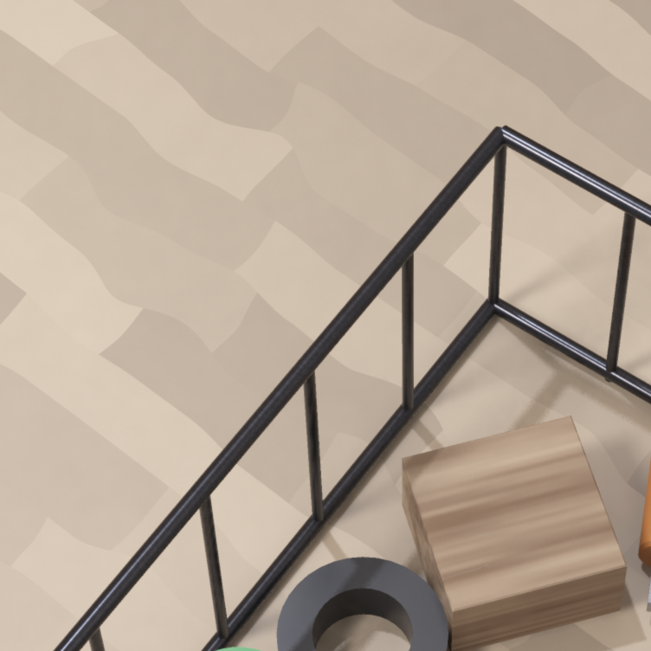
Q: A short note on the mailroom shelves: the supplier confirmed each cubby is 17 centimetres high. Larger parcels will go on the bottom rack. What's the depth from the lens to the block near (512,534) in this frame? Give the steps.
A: Real size ≈ 6.3 cm
Edges: (420, 558), (605, 509)
Size in the image = √((605 - 420)² + (558 - 509)²) = 191 px
Focal length ≈ 2620 px
Depth = focal length × real size / size in the image = 2620 × 6.3 / 191 = 86.4 cm
